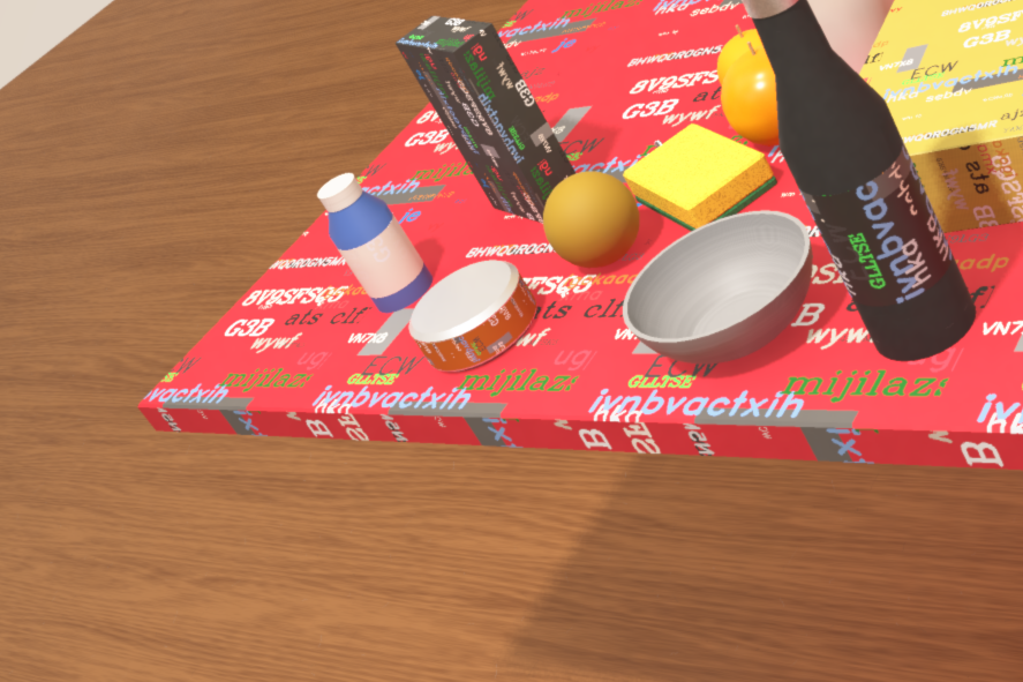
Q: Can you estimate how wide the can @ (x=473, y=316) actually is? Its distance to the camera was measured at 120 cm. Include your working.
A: Depth = 120.0 cm (from the question)
Opposite edges: (422, 350), (524, 282)
Size in the image = √((524 − 422)² + (350 − 282)²) = 123 px
Focal length ≈ 1580 px
True size = depth × size in the image ÷ focal length = 120.0 × 123 ÷ 1580 = 9.3 cm
